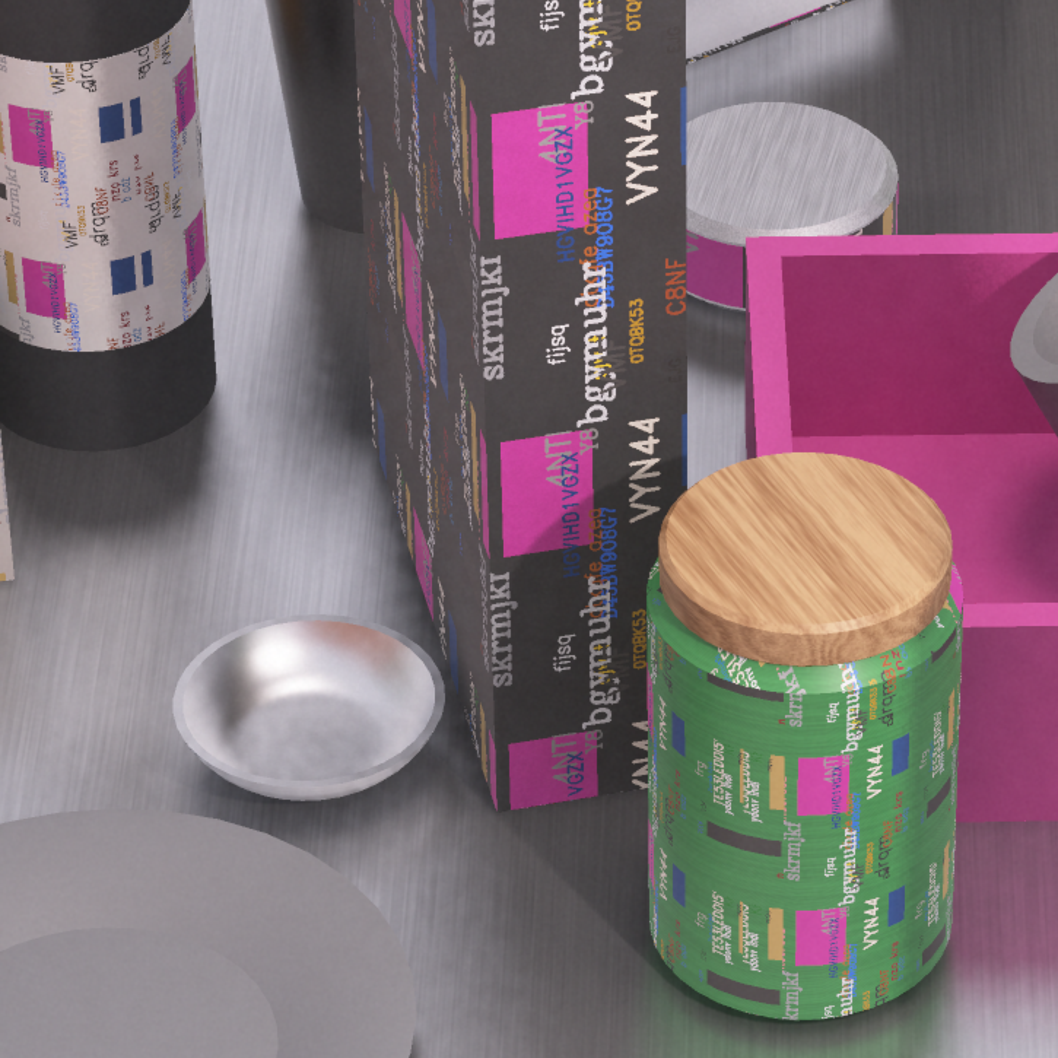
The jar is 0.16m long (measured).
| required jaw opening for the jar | 0.09m |
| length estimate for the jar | 0.16m |
